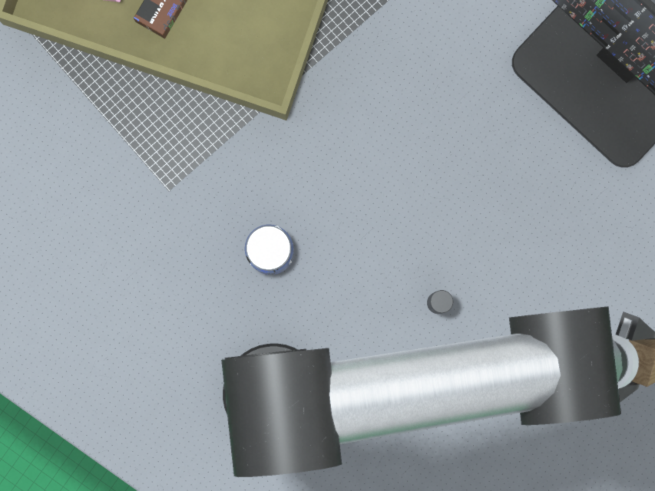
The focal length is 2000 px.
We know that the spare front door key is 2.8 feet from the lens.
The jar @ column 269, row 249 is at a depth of 8 feet.
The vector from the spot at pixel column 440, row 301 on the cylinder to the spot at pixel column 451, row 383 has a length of 2 feet.
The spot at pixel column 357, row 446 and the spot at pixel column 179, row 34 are 2 feet apart.
